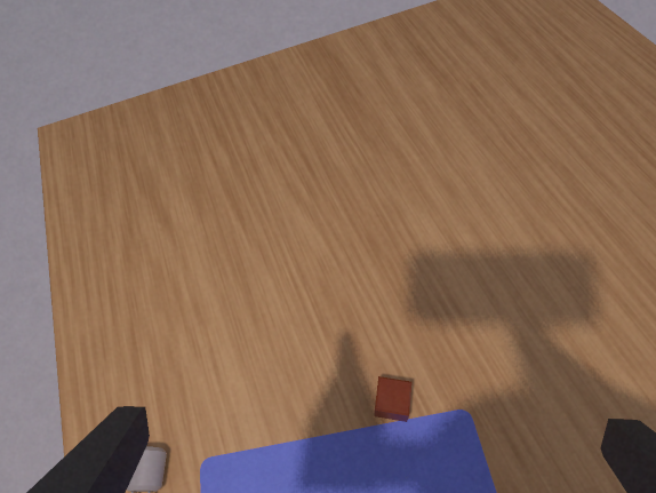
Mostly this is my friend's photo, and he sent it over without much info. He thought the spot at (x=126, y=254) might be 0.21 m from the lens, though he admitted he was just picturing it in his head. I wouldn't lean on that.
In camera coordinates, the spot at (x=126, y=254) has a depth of 0.466 m.
